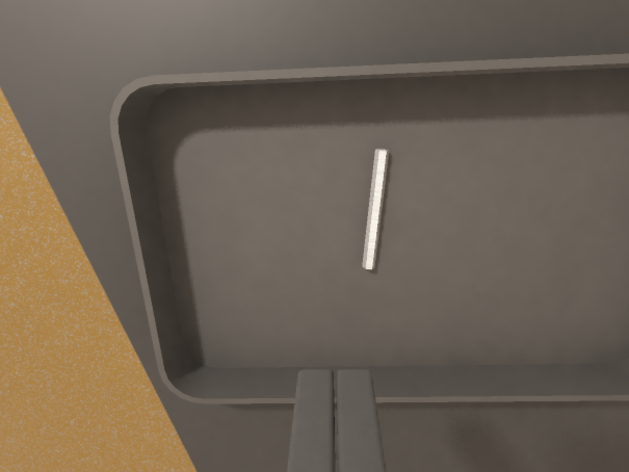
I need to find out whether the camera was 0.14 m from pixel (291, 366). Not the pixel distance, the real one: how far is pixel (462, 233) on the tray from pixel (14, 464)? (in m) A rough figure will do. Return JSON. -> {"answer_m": 1.9}
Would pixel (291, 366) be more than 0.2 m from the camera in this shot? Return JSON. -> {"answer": true}
